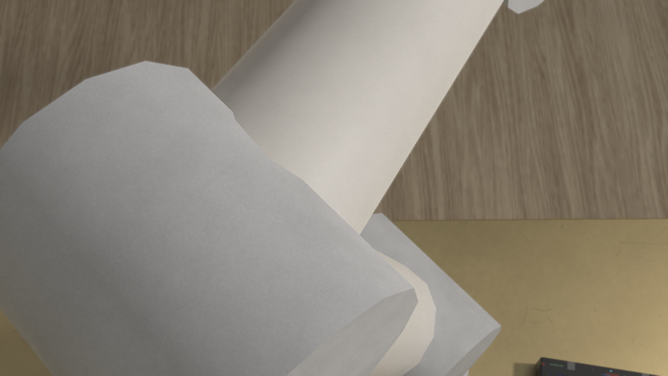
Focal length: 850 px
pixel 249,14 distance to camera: 168 centimeters
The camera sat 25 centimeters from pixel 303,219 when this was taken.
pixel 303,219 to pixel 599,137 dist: 142.9 centimeters
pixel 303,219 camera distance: 25 centimeters
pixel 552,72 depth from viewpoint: 164.9 centimeters
